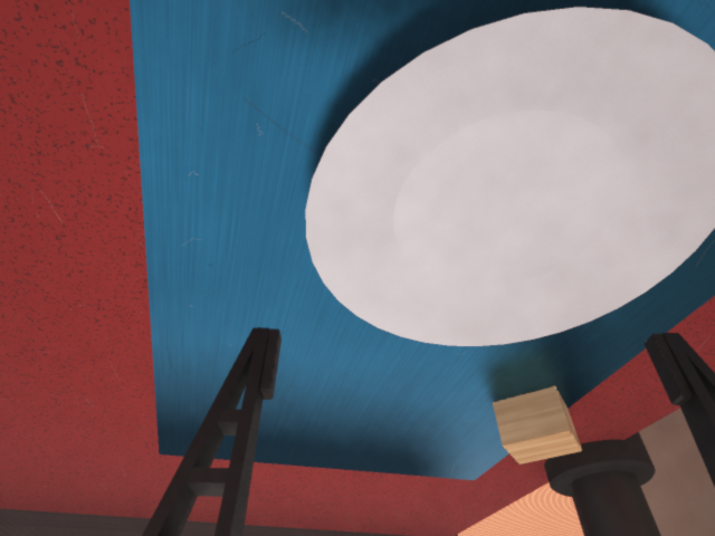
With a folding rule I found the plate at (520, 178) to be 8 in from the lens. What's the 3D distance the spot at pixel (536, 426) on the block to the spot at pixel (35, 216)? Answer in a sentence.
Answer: Taking depth into account, the spot at pixel (536, 426) on the block and the spot at pixel (35, 216) are 13.1 in apart.
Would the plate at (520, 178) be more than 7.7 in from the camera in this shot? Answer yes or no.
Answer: Yes.
